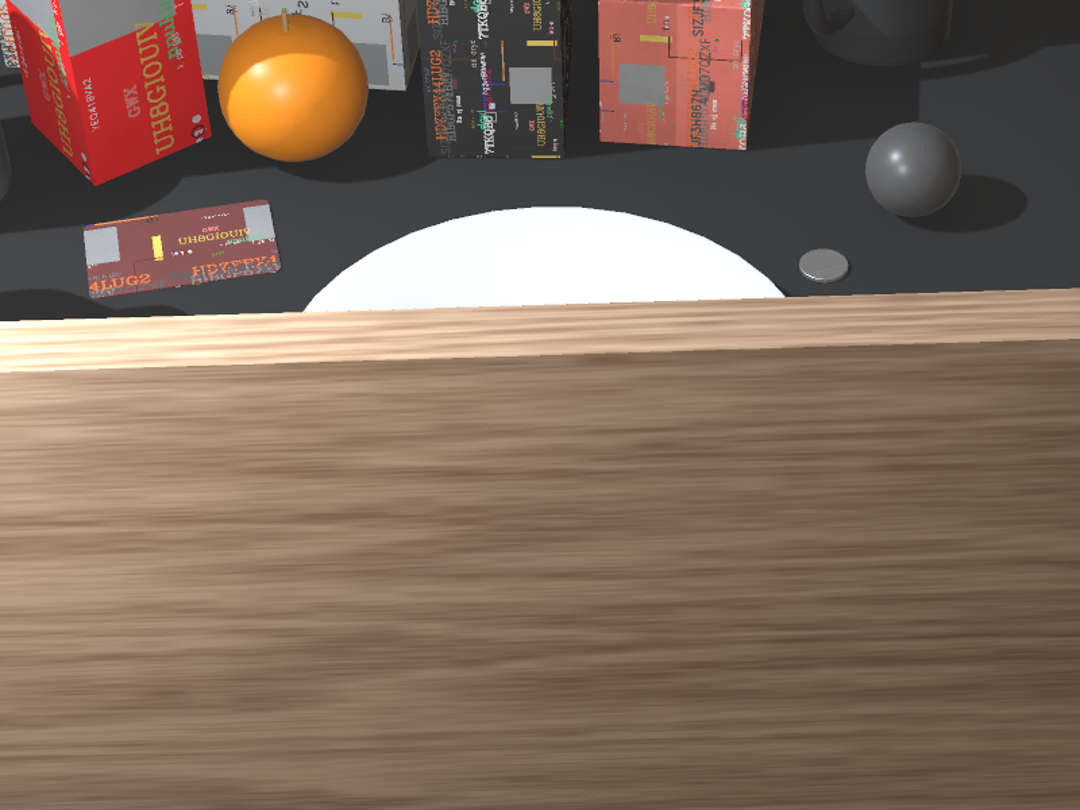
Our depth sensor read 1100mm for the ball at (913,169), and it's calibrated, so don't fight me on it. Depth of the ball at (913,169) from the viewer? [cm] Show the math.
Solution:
Depth = 110.0 cm (from the question)
There's nothing to calculate: the depth is 110.0 cm.
